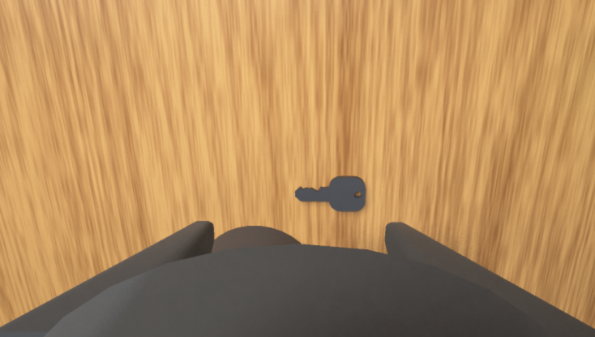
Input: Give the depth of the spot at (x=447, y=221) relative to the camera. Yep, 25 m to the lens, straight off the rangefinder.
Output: Roughly 25 cm. The 25 m figure must have the wrong number or unit.
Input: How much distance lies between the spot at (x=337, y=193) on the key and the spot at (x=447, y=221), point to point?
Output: Around 6 cm.
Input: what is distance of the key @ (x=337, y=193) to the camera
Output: Around 24 cm.
